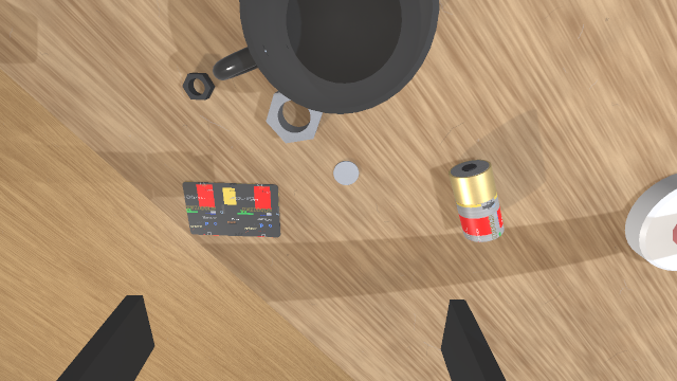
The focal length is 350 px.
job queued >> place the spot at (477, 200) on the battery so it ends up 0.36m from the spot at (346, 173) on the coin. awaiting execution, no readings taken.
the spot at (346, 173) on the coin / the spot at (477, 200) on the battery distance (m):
0.108
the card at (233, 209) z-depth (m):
0.322
